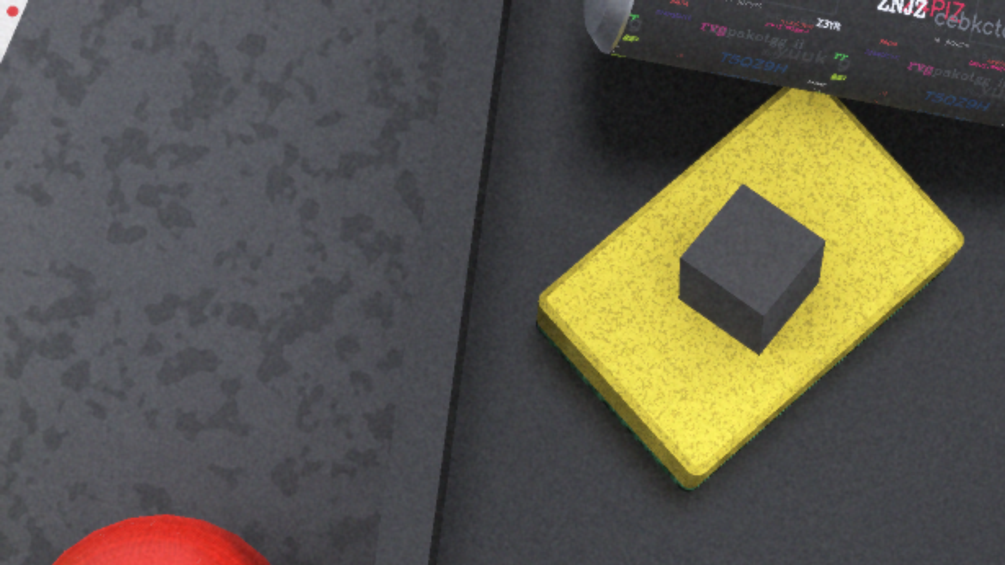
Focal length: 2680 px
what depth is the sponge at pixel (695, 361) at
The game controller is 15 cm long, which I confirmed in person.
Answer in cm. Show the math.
Real size ≈ 9.8 cm
Edge pixels: (604, 403), (887, 154)
Size in the image = √((887 − 604)² + (403 − 154)²) = 377 px
Distance = focal length × real size / size in the image = 2680 × 9.8 / 377 = 69.7 cm
